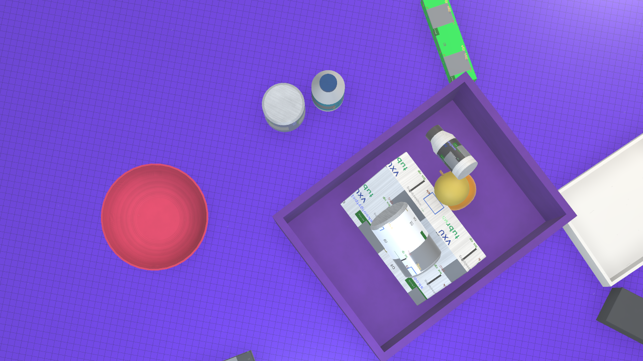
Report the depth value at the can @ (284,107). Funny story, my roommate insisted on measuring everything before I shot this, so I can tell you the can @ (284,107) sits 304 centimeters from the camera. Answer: 304 centimeters
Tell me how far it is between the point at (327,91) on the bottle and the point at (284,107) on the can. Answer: 11 centimeters
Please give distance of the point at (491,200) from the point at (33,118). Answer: 103 centimeters
